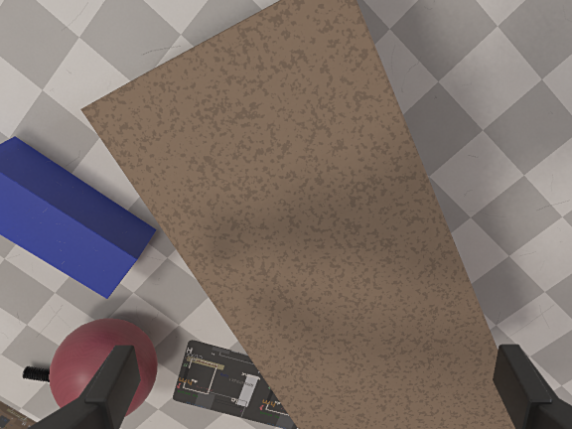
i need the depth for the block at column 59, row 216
roughly 233 millimeters
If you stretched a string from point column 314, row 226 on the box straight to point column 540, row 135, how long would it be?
roughly 133 millimeters
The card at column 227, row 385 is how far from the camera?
roughly 316 millimeters
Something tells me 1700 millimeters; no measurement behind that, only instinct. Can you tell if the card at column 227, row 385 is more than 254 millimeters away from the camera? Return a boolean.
true
